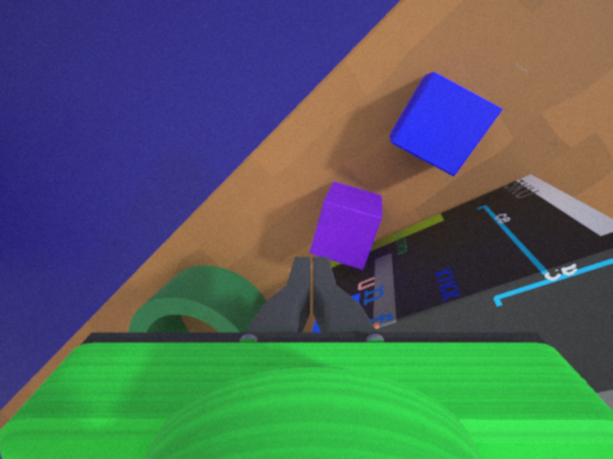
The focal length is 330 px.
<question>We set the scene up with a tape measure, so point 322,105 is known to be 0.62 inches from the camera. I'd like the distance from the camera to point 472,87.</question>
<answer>7.4 inches</answer>
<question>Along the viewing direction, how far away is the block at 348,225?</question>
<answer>7.4 inches</answer>
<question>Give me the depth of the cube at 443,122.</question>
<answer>6.5 inches</answer>
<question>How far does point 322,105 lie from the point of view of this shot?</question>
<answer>About 8.2 inches, going by the photo. Is 0.62 inches a typo?</answer>
